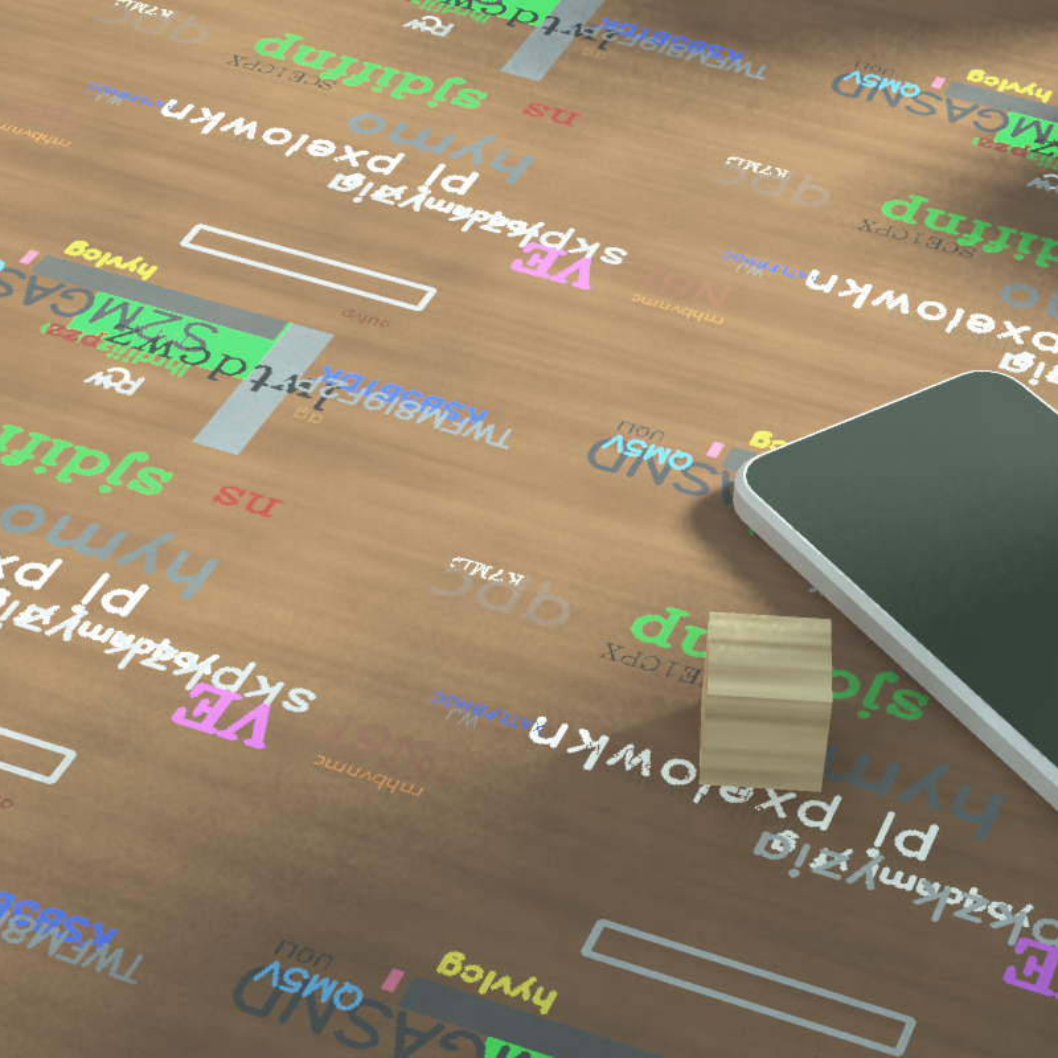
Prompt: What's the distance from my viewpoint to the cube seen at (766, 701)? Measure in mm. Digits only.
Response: 543

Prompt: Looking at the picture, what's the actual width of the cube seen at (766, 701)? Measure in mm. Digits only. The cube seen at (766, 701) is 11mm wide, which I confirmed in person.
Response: 11

